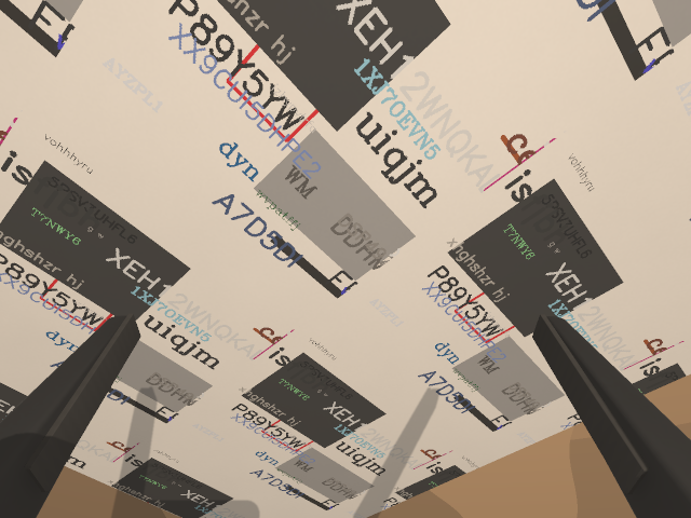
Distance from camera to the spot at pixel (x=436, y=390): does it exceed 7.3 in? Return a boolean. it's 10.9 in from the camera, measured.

True

